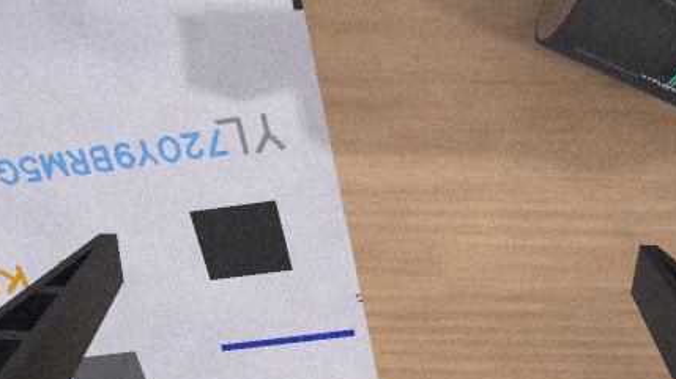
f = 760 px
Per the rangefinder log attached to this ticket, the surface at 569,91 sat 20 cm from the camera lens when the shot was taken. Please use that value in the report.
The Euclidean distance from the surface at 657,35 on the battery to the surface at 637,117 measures 4.1 cm.
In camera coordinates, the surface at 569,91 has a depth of 20 cm.
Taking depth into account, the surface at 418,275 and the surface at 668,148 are 8.1 cm apart.
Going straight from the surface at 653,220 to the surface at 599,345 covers 4.7 cm.
